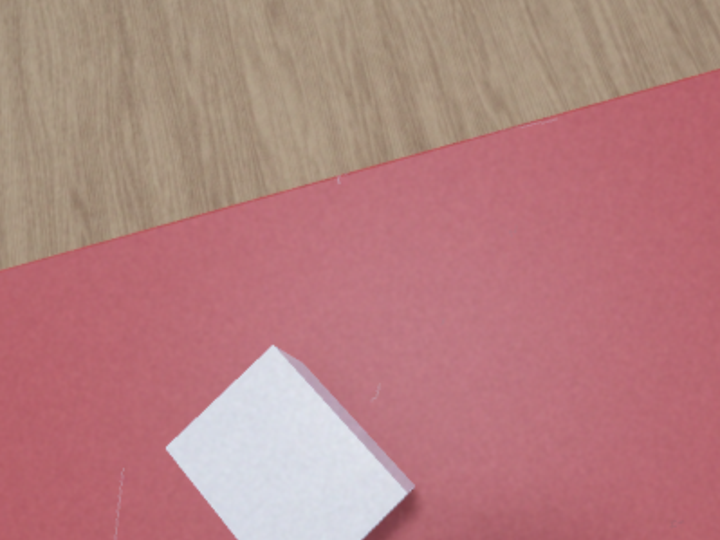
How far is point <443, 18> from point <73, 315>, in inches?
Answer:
34 in
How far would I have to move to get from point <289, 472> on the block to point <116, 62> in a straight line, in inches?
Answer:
39.7 in
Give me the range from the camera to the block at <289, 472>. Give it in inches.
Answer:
8.5 in
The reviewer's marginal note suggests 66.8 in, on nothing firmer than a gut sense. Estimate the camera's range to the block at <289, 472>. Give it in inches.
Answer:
8.5 in
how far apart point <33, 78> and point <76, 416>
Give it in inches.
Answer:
38.3 in
